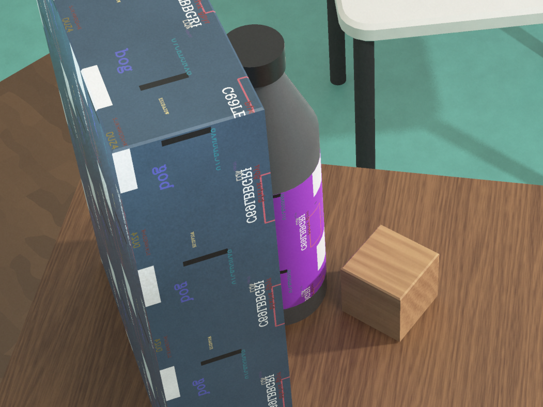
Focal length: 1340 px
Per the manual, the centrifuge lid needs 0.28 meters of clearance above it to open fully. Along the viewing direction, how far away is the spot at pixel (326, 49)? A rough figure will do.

2.39 meters

